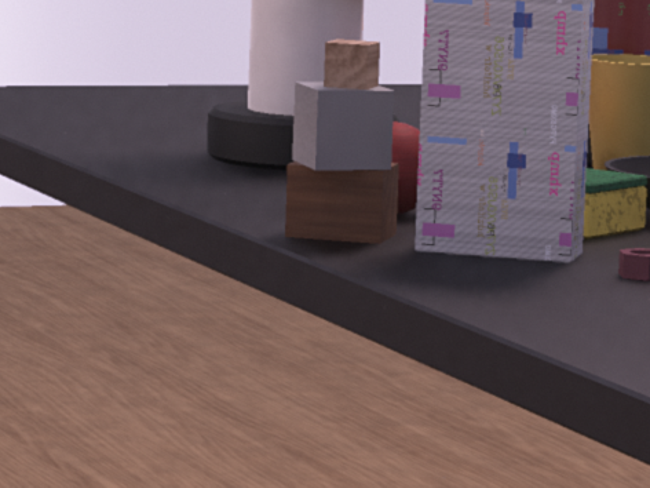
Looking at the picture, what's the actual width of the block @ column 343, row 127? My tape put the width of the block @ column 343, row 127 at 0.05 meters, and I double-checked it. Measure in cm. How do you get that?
Physical span = 5.0 cm (as stated)
Answer: 5.0 cm
